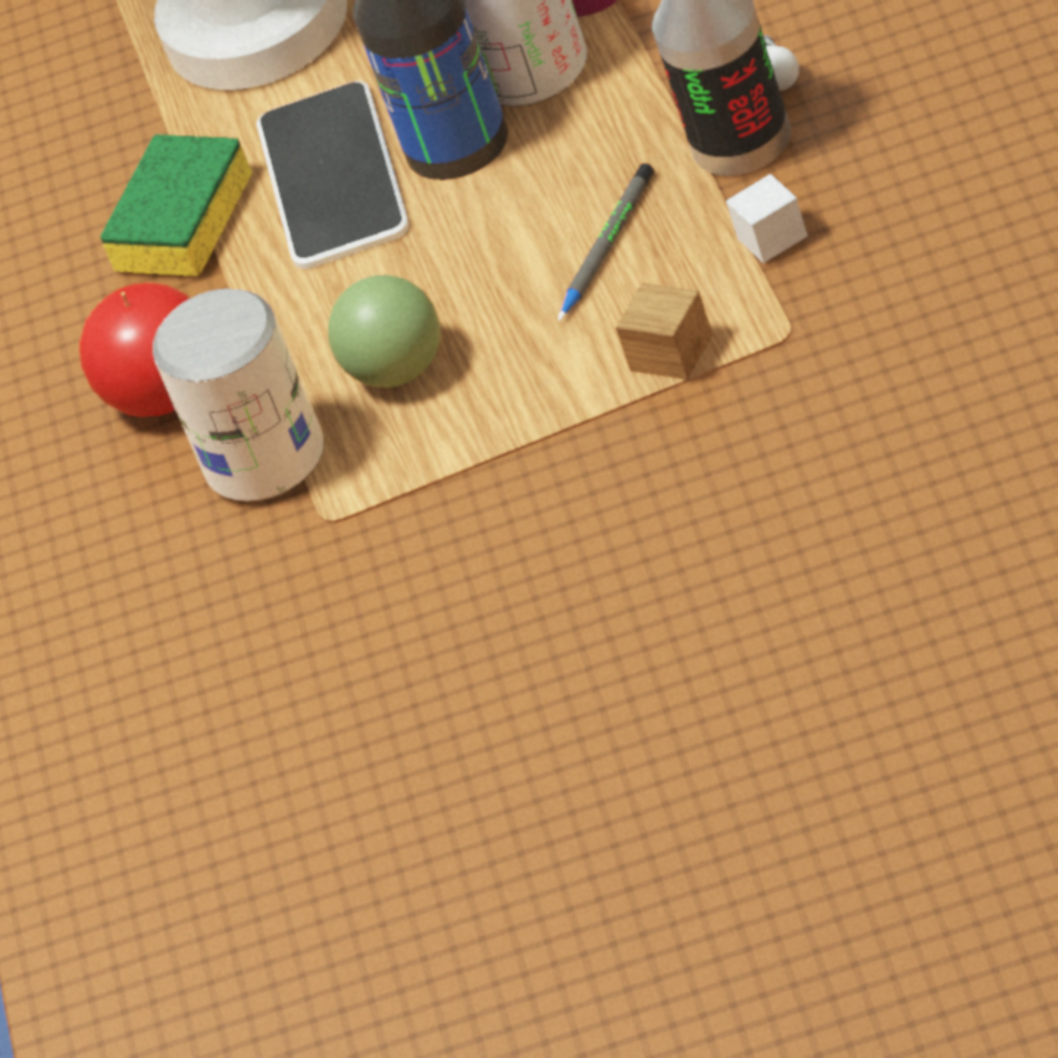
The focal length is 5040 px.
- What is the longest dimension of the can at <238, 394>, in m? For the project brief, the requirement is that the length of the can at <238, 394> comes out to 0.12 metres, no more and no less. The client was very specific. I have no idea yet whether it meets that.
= 0.13
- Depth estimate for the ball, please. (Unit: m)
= 2.94
